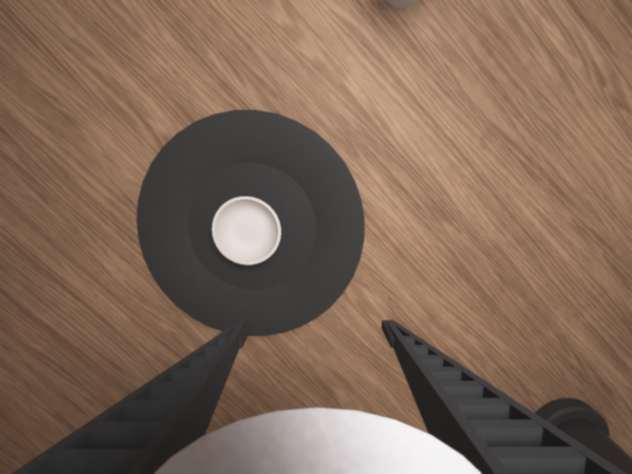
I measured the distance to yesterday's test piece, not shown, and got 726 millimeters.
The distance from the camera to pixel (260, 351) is 423 millimeters.
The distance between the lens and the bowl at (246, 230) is 386 millimeters.
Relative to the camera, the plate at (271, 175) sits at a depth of 378 millimeters.
